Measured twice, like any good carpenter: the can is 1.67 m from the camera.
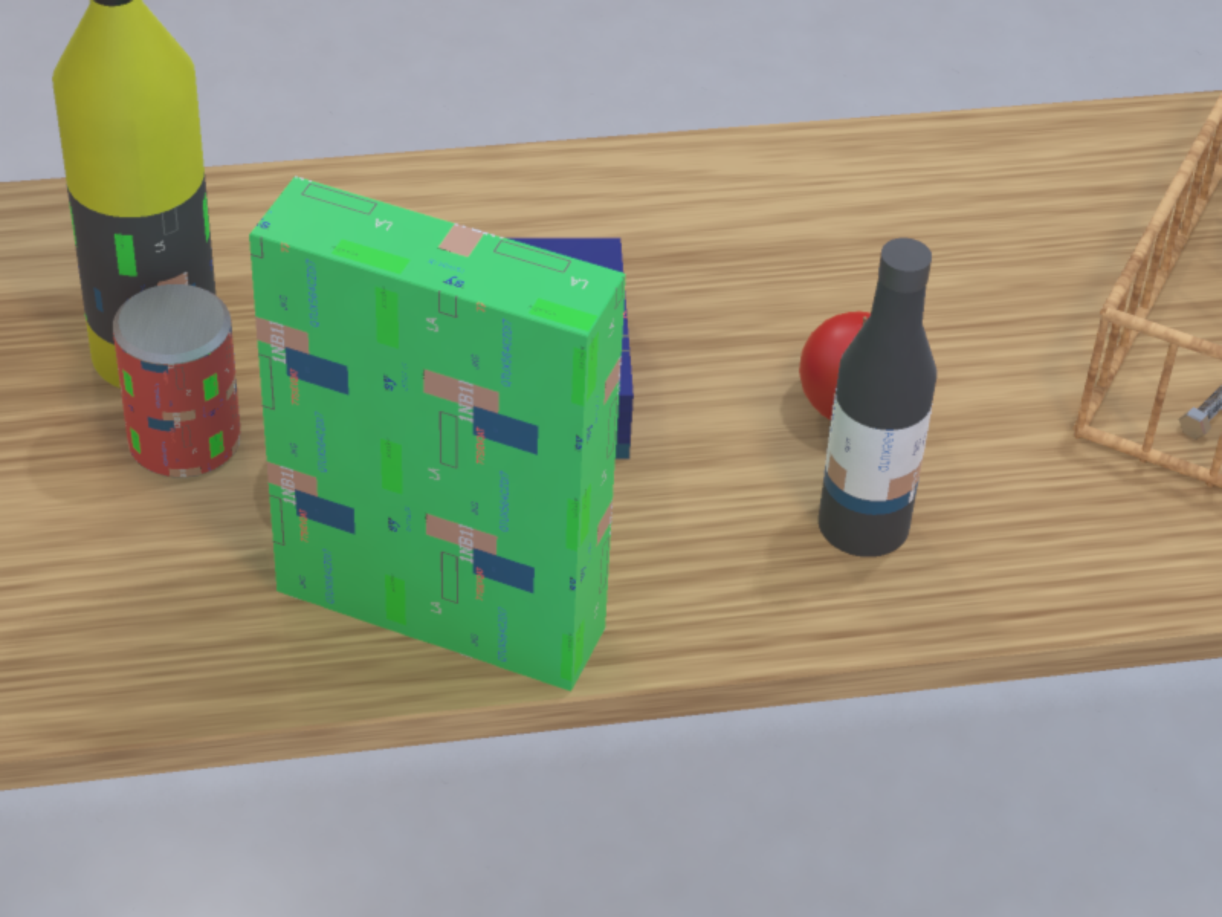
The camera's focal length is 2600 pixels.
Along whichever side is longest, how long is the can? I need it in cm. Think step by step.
Distance = 167.0 cm (given)
Edge pixels: (168, 284), (185, 476)
Span in the image = sqrt((185 - 168)^2 + (476 - 284)^2) = 193 px
True span = distance * span in the image / focal length = 167.0 * 193 / 2600 = 12.4 cm
